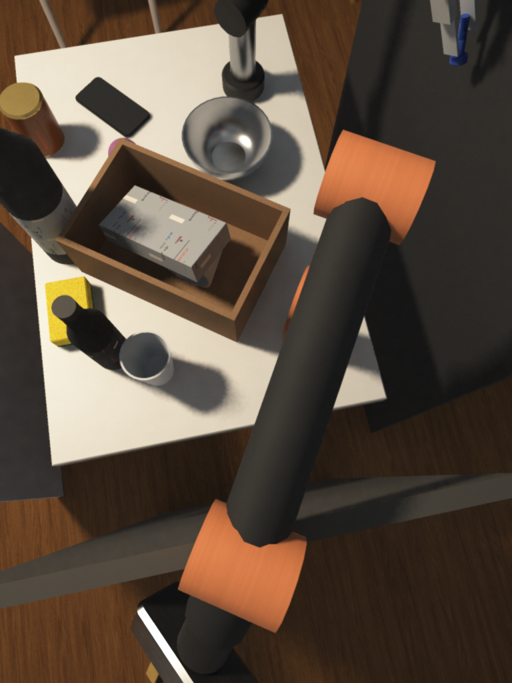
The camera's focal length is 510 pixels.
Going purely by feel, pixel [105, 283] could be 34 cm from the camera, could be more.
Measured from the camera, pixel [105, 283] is 87.6 cm away.
